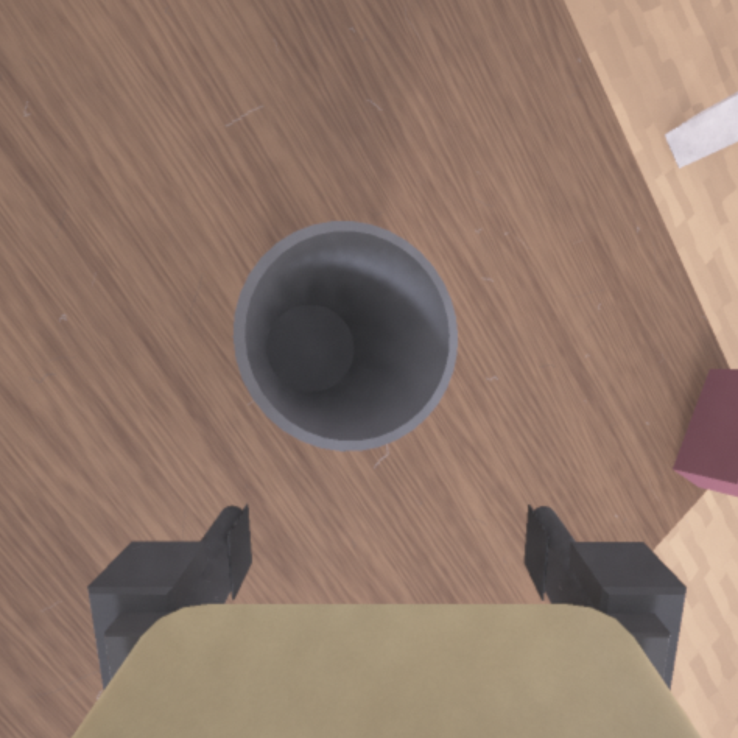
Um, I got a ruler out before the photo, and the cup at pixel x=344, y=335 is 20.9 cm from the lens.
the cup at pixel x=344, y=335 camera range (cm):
20.9
